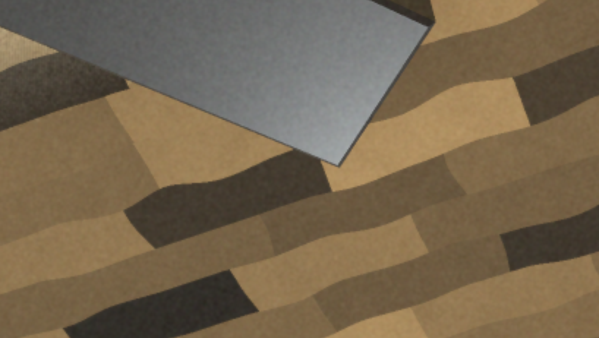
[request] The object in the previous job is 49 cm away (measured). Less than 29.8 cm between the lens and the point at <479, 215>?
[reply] No
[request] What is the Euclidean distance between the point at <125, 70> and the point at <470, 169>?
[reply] 14.4 cm
